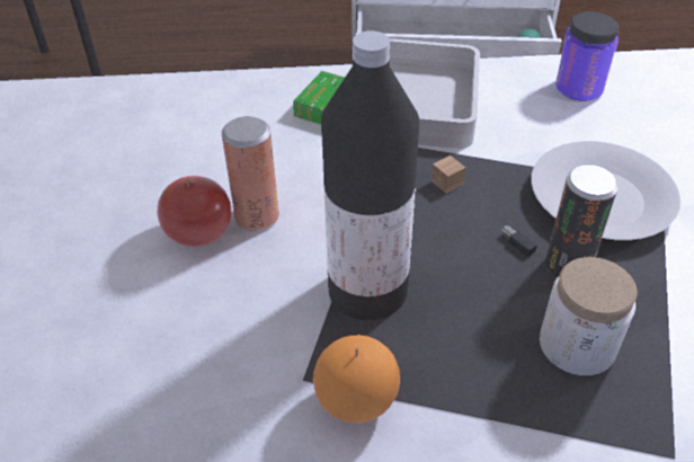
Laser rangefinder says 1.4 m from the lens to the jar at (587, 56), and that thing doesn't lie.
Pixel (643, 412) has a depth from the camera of 0.98 m.
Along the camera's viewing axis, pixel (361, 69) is 0.84 m out.
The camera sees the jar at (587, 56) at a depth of 1.4 m.
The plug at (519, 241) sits 1.18 m from the camera.
